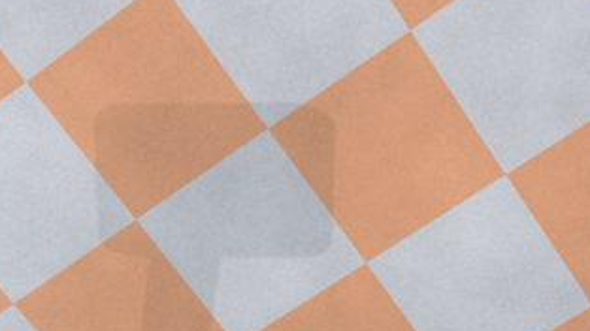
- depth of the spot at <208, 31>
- I'd estimate 7.4 in.
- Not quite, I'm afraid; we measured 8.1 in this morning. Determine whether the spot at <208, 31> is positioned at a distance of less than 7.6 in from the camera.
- nope
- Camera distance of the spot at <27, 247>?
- It's 8.9 in away.
